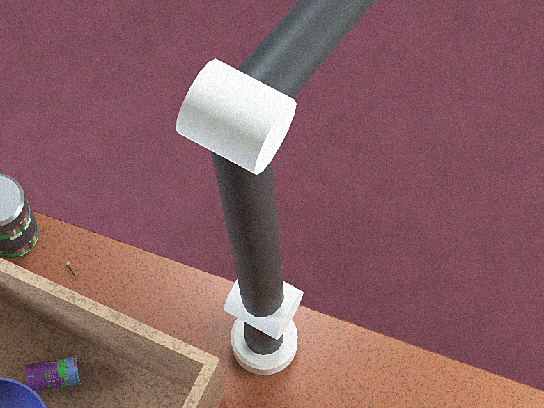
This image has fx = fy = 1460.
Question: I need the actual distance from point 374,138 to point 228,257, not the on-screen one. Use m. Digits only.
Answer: 0.34

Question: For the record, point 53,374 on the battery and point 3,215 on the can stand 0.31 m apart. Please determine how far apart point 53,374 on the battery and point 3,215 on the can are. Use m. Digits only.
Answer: 0.31

